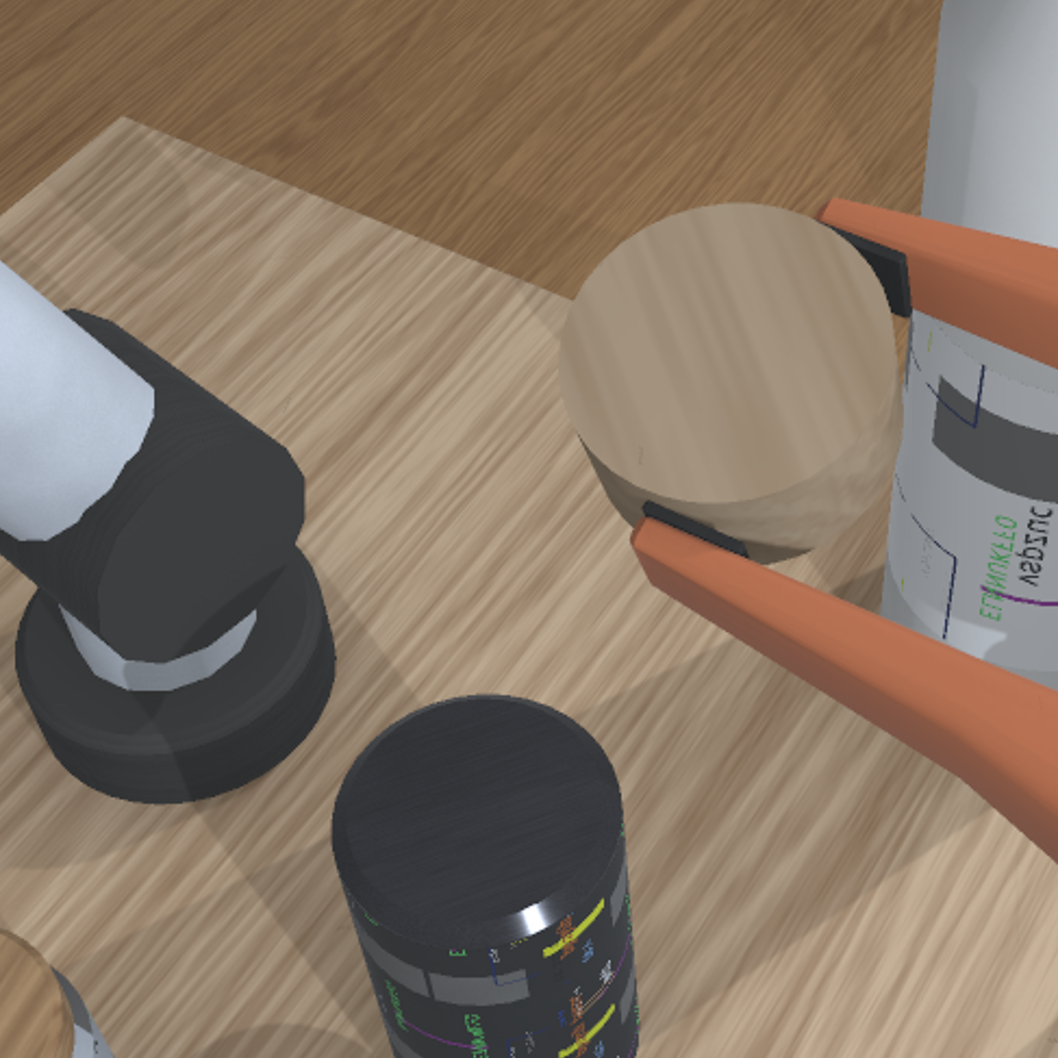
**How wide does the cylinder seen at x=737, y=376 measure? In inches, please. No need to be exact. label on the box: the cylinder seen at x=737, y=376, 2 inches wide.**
2 inches

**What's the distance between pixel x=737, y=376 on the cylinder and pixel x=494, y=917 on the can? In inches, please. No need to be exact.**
7 inches

